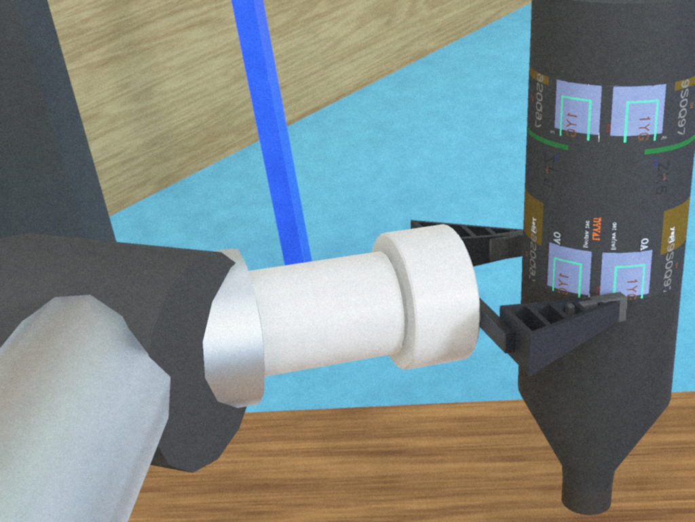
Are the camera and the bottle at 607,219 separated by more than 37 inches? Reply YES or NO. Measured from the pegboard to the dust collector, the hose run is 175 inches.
NO
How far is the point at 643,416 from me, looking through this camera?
26 inches
